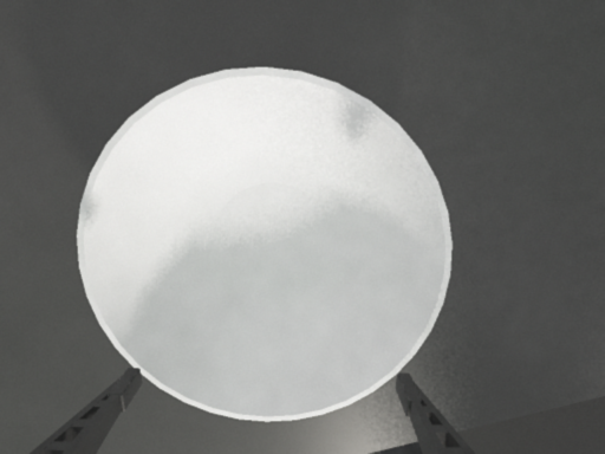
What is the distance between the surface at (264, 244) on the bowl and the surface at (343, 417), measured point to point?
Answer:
5.7 in
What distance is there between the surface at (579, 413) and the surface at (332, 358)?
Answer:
52.8 in
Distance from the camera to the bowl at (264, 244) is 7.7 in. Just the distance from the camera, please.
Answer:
7.7 in
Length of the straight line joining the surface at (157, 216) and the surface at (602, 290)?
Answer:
11.5 in
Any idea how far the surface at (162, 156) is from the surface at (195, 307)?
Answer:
3.7 in
